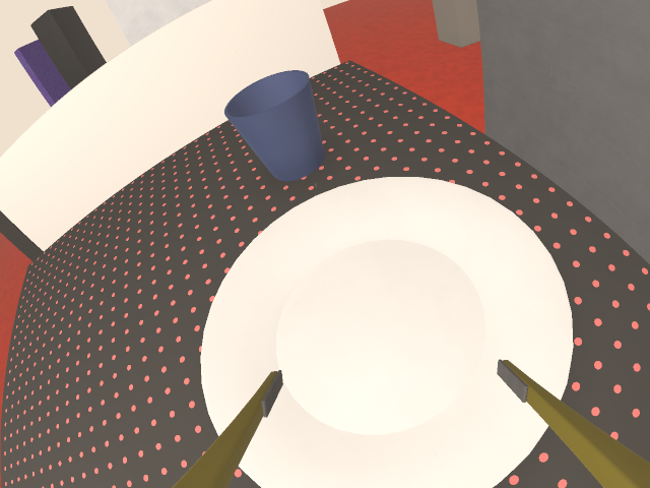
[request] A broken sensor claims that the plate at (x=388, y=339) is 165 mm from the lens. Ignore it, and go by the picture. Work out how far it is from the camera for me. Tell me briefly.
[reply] About 216 mm.
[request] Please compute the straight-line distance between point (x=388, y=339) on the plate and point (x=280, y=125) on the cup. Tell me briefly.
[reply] About 202 mm, straight-line.
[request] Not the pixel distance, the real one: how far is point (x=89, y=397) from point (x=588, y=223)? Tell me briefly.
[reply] Close to 475 mm.
